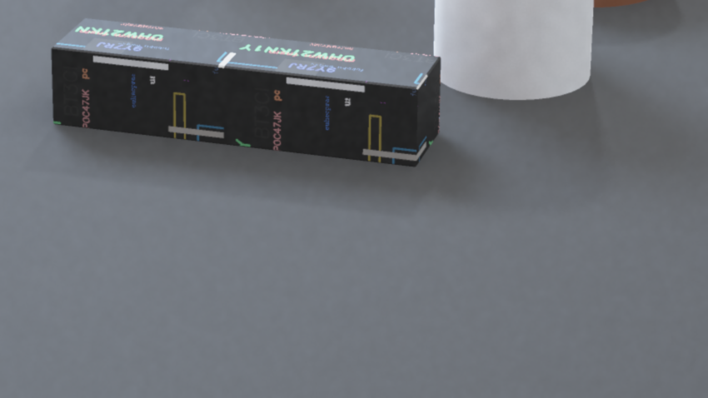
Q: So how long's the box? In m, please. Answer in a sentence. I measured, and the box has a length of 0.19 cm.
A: About 0.19 meters, going by the photo. Is 0.19 cm a typo?
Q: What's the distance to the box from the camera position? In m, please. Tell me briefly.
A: Estimated at 1.32 meters.
